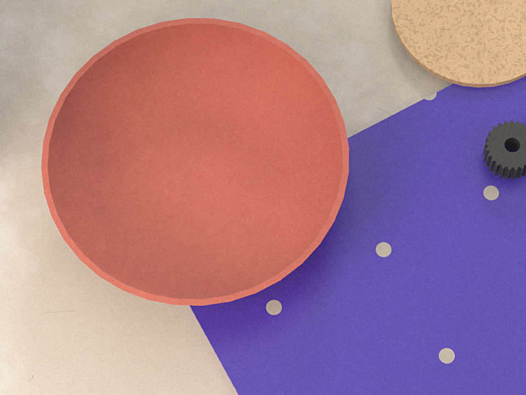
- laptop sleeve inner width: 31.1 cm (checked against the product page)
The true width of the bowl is 14.4 cm.
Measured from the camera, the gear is 88.8 cm away.
